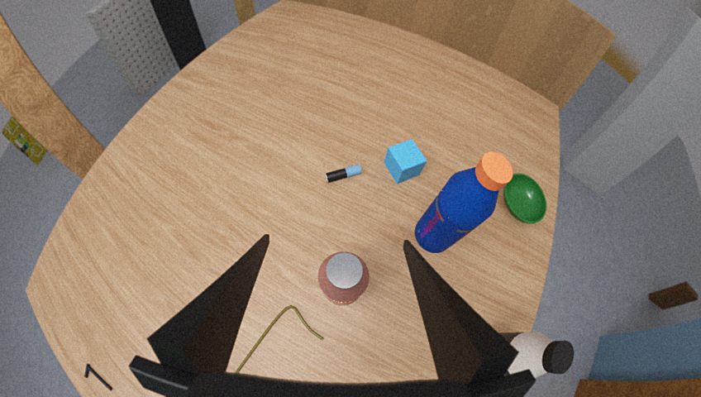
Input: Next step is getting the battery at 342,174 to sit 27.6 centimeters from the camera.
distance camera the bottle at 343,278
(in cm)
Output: 21.4
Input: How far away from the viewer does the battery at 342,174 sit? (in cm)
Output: 36.5
